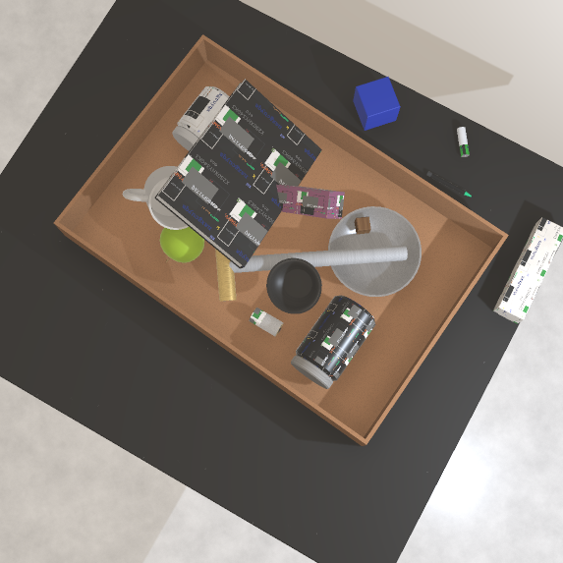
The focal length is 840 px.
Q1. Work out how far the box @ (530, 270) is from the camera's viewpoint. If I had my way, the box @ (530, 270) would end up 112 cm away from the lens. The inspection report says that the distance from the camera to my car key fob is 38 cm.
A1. The distance between the lens and the box @ (530, 270) is 136 cm.

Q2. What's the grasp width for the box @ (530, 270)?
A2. Measured across, the box @ (530, 270) comes to 5 cm.

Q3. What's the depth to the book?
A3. The book sits 130 cm from the camera.

